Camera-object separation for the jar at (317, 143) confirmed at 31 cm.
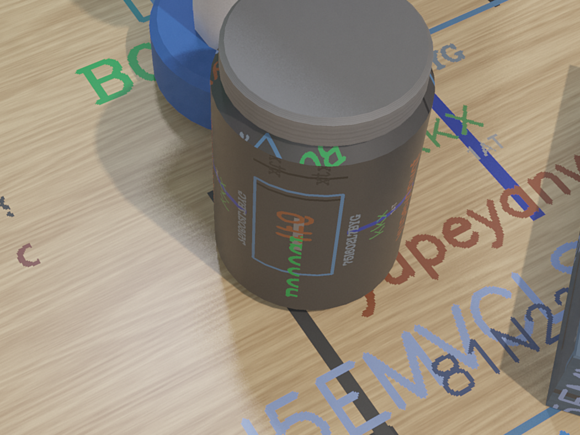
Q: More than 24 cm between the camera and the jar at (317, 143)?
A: yes
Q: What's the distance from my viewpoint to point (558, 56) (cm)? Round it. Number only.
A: 47
